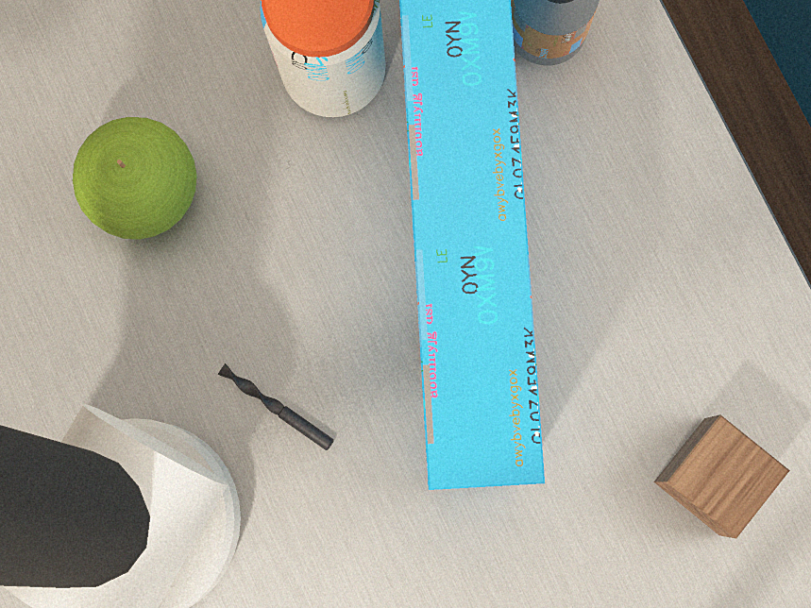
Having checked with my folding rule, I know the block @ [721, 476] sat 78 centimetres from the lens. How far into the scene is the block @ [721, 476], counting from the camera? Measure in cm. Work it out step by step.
Distance ~ 78.0 cm (your figure)
Answer: 78.0 cm
